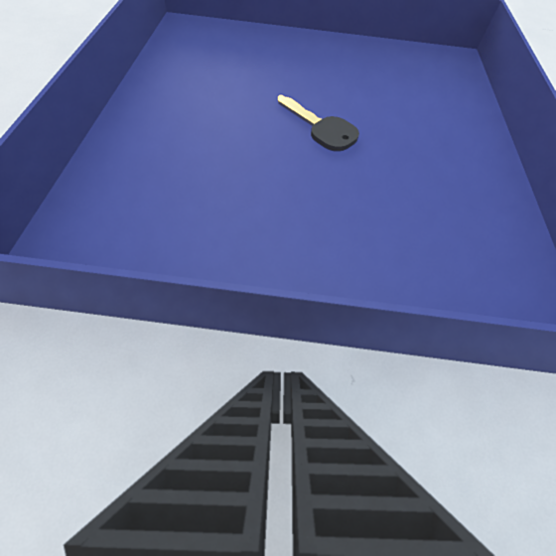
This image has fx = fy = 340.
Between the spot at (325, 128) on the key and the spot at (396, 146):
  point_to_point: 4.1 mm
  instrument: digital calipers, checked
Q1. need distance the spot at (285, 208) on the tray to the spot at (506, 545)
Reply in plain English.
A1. About 14.2 centimetres, straight-line.

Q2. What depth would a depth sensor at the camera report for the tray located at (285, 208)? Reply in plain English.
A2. Maybe 16.1 centimetres.

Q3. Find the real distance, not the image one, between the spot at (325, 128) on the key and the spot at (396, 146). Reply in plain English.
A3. I think there's been a mix-up: it looks like 4.1 centimetres, not 4.1 mm.

